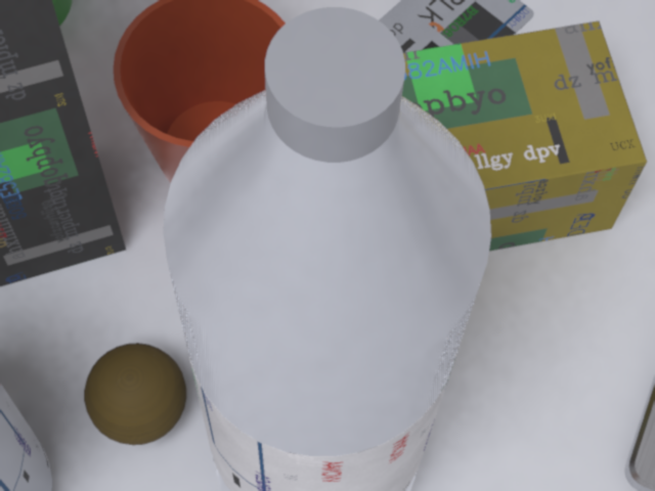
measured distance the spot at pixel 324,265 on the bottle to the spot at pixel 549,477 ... 284 mm.
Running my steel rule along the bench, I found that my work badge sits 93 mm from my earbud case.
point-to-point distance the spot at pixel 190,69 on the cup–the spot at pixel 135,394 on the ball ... 162 mm.
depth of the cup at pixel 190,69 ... 604 mm.
